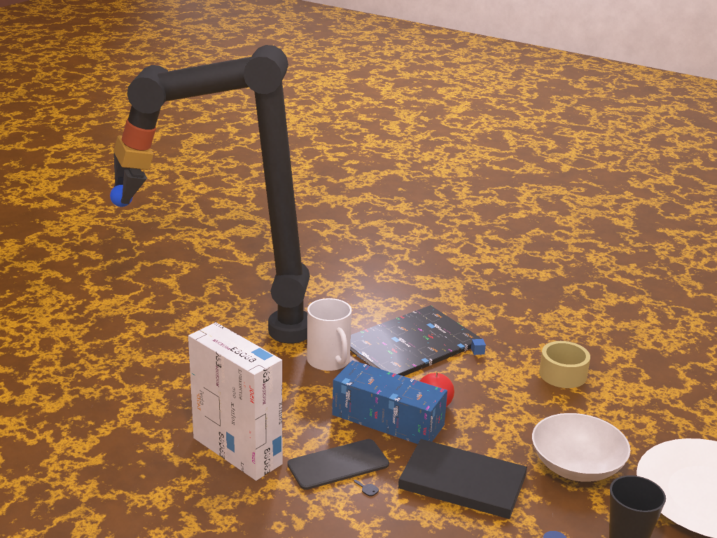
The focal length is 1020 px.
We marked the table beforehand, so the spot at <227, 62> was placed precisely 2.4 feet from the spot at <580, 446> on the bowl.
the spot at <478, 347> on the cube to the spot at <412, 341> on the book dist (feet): 0.3
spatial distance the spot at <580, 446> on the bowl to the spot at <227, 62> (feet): 2.4
